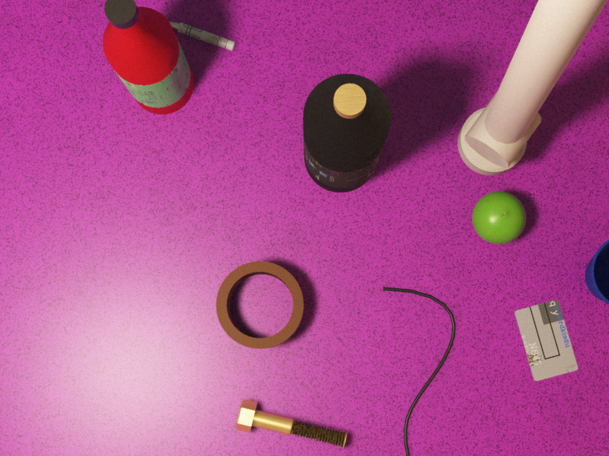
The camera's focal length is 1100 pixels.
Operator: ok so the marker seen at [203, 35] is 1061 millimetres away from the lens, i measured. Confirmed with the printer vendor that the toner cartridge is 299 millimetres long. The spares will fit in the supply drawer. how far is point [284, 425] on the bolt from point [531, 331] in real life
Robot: 249 millimetres
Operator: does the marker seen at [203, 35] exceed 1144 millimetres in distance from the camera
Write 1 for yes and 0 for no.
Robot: 0
